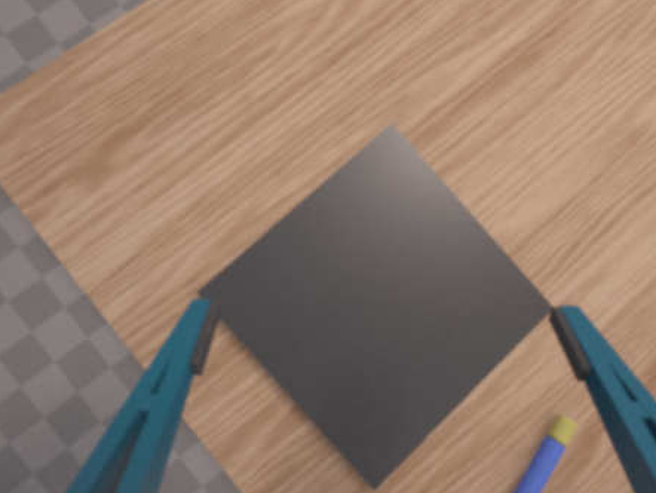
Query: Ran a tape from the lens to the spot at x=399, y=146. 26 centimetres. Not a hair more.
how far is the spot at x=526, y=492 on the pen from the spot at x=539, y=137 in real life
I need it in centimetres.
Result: 18.1 centimetres
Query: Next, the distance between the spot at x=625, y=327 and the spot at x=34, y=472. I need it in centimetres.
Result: 30.1 centimetres
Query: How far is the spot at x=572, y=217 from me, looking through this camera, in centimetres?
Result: 27.4 centimetres
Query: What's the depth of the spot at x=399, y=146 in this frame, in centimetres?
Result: 26 centimetres
